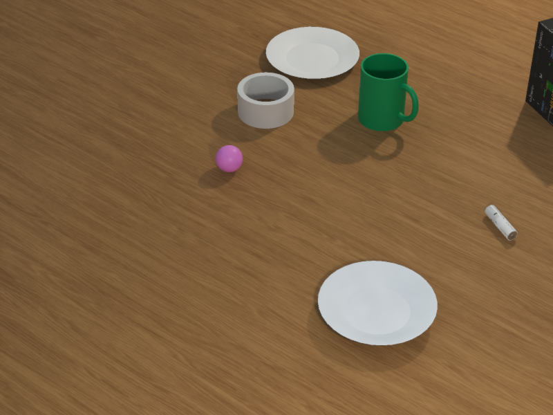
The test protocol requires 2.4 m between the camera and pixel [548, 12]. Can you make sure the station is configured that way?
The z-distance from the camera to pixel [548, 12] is 2.3 m.
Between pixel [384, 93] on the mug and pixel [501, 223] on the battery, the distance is 0.3 m.
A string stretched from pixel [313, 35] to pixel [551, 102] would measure 0.5 m.
